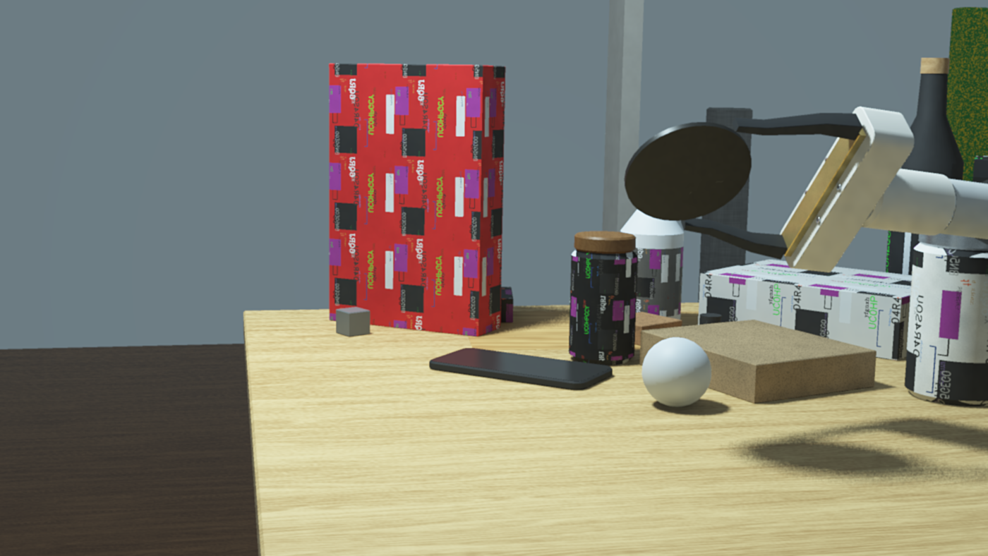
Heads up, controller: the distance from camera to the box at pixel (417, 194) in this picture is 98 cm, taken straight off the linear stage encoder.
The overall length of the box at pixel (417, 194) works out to 21 cm.
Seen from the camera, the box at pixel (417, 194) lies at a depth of 98 cm.
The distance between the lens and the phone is 84 cm.
